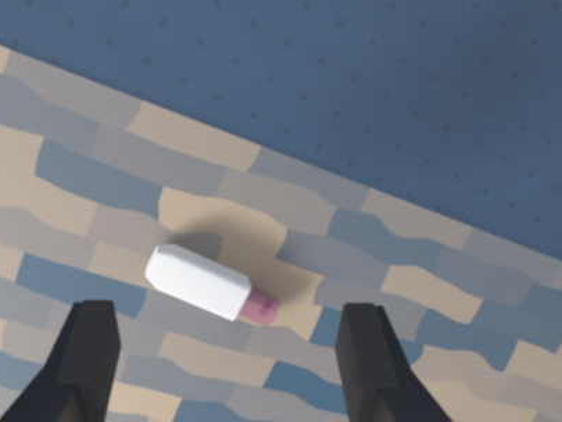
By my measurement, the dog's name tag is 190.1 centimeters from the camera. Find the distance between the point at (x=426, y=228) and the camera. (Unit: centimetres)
22.3
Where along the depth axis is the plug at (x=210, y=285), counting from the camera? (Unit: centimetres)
19.4
